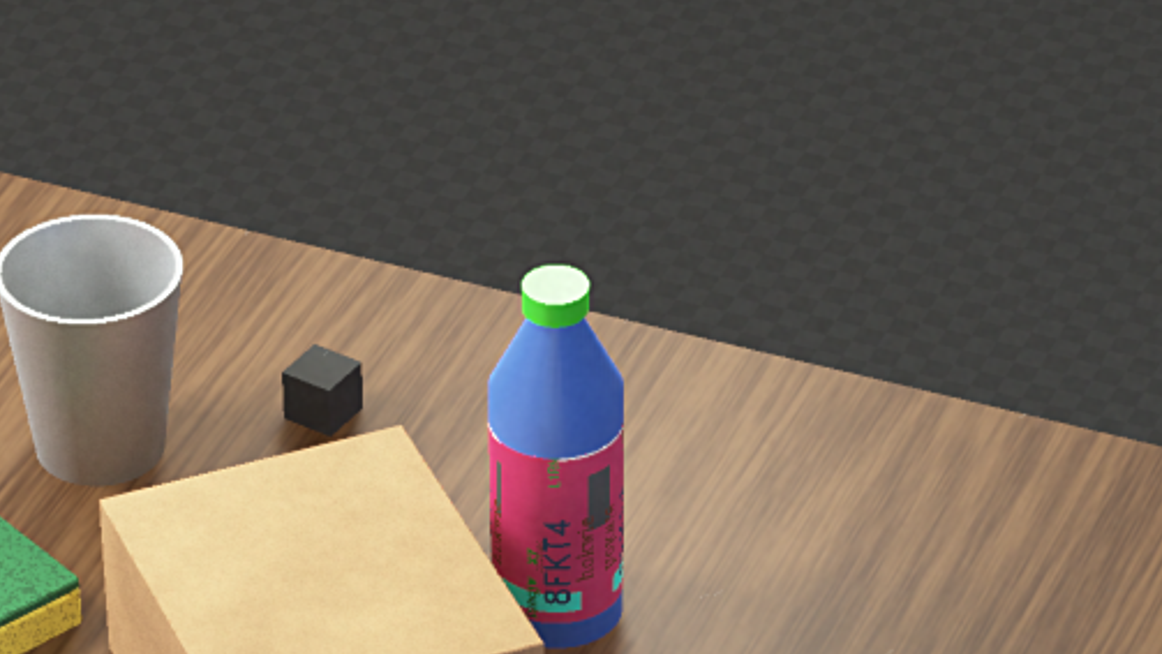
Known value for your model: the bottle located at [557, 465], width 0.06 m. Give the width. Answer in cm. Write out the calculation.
Real size ≈ 6.0 cm (from the question)
Answer: 6.0 cm
